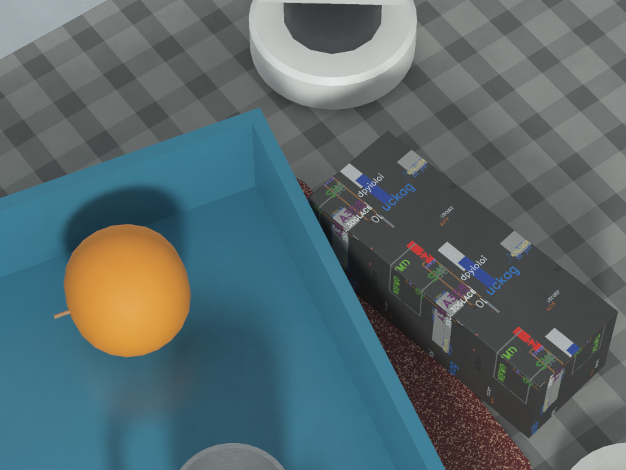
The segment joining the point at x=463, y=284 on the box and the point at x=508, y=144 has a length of 17 cm.
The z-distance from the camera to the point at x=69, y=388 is 122 cm.
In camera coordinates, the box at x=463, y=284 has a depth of 118 cm.
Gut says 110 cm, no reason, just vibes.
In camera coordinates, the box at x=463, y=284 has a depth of 118 cm.
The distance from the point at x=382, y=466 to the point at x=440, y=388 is 7 cm.
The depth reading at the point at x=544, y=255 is 119 cm.
